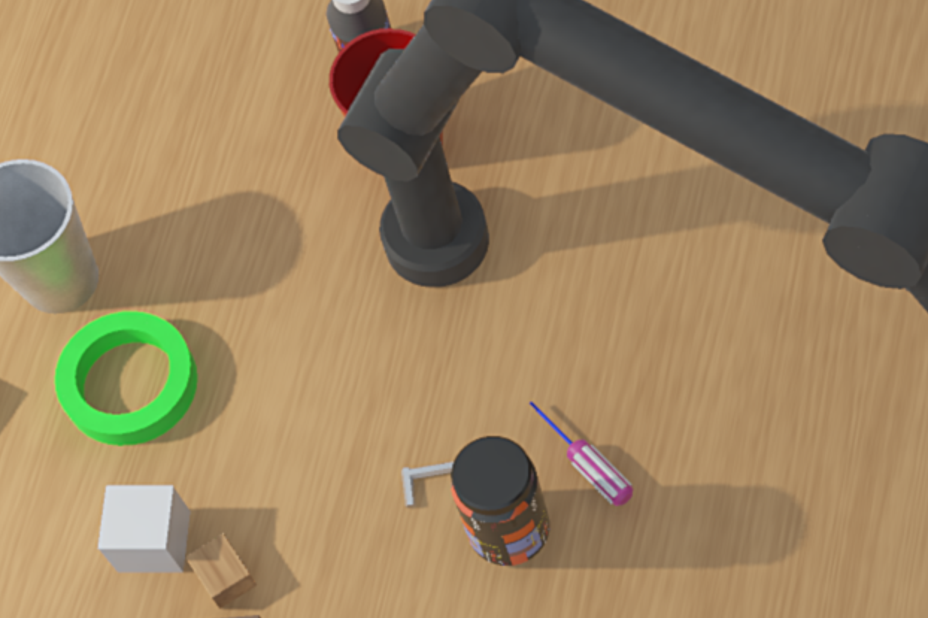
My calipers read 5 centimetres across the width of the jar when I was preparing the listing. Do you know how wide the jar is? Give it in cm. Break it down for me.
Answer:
Actual span ≈ 5.0 cm, as given
There's nothing to calculate: the width is 5.0 cm.
